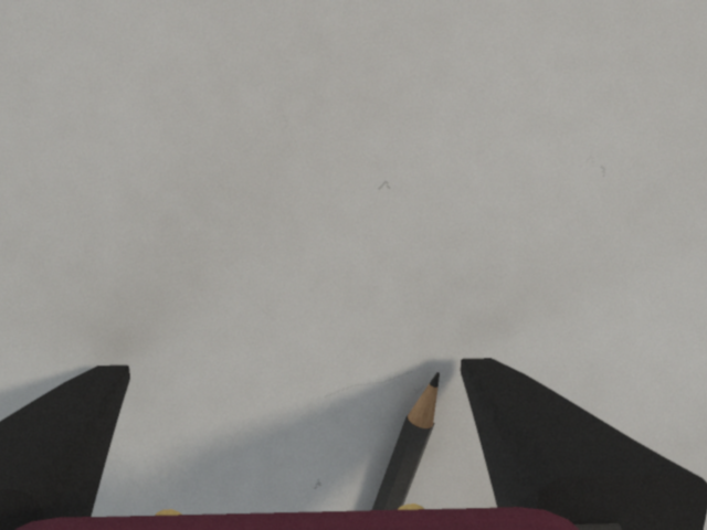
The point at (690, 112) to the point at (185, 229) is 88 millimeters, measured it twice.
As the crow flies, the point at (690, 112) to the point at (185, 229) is 88 millimeters.
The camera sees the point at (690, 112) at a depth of 139 millimeters.
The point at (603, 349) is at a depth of 156 millimeters.
